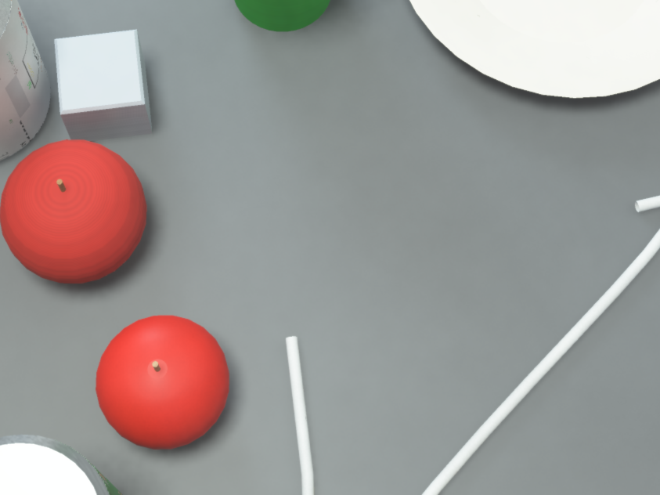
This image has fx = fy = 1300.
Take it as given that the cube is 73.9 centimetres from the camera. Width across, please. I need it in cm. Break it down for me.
Depth = 73.9 cm (as stated)
Edges: (59, 91), (146, 81)
Size in pixels = √((146 − 59)² + (91 − 81)²) = 88 px
Actual size = depth × size in pixels / focal length = 73.9 × 88 / 1300 = 5.0 cm
